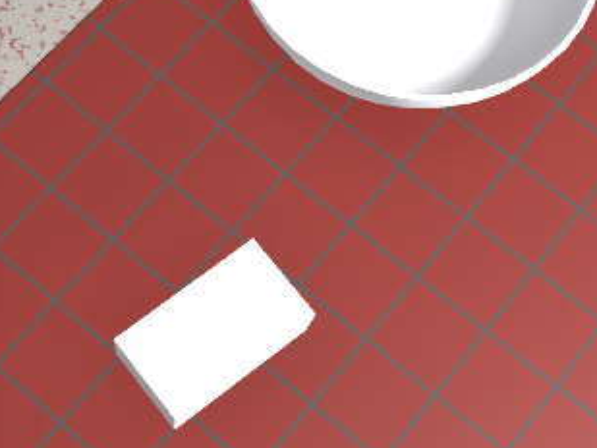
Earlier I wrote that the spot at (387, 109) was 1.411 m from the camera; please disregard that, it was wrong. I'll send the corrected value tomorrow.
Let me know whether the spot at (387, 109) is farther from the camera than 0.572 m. No
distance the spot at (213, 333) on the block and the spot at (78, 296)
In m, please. The segment joining the spot at (213, 333) on the block and the spot at (78, 296) has a length of 0.074 m.
